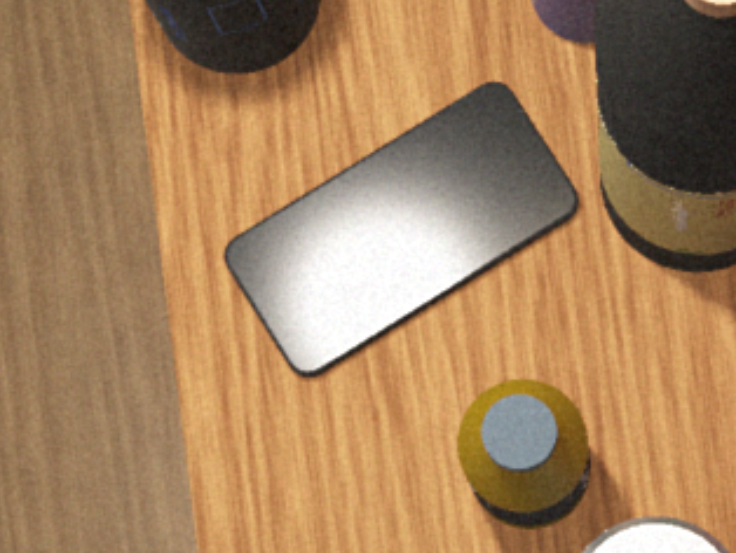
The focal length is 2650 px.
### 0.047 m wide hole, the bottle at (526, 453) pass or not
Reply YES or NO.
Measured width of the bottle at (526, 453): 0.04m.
YES

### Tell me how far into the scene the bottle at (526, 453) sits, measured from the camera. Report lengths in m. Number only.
0.787

